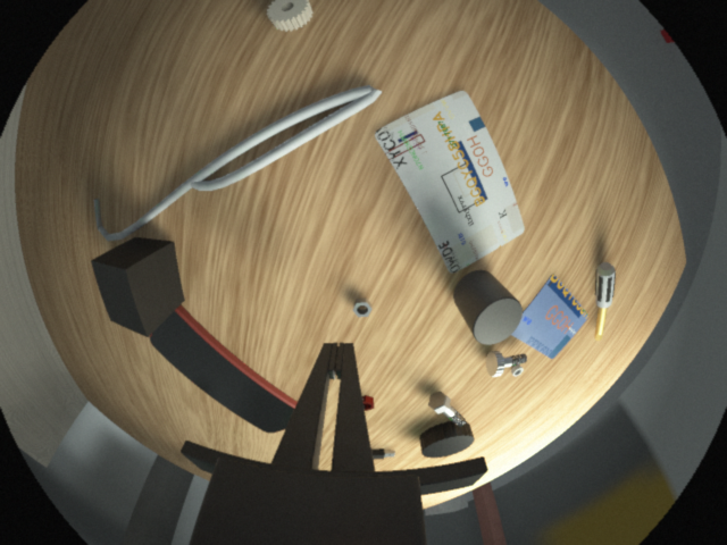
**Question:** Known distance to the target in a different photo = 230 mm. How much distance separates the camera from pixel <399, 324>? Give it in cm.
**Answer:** 14.5

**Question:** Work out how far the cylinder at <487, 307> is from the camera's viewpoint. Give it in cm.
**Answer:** 10.1

